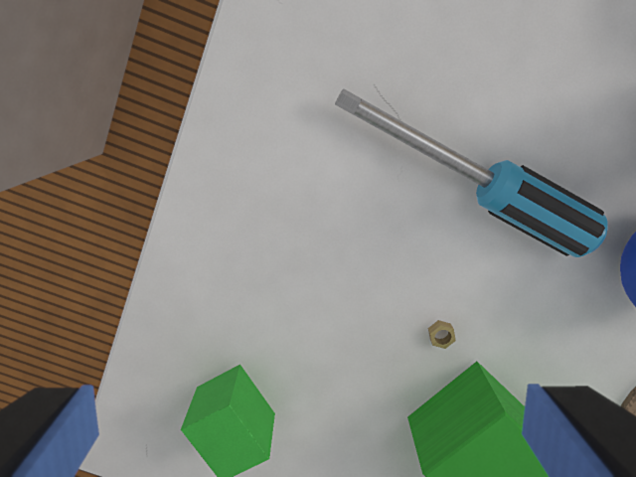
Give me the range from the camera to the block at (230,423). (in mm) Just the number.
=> 267
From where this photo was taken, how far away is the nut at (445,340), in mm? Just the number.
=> 294
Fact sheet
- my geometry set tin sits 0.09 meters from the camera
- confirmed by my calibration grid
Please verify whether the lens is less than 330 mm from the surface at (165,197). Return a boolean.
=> True
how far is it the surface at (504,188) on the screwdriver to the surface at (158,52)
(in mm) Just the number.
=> 856
